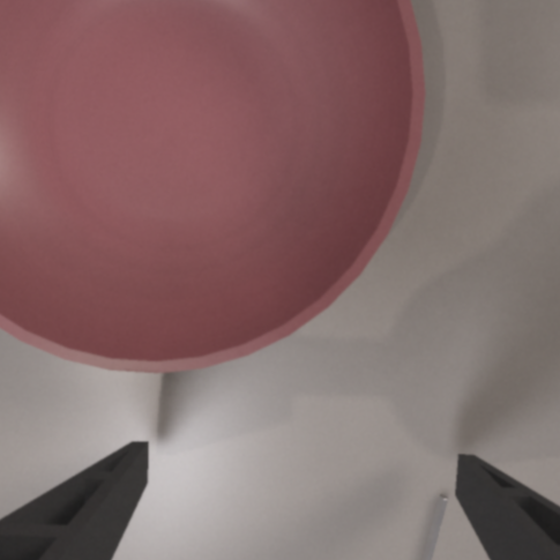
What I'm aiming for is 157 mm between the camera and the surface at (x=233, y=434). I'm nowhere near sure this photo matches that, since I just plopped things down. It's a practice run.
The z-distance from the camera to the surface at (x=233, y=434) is 148 mm.
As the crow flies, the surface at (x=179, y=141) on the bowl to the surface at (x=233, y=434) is 95 mm.
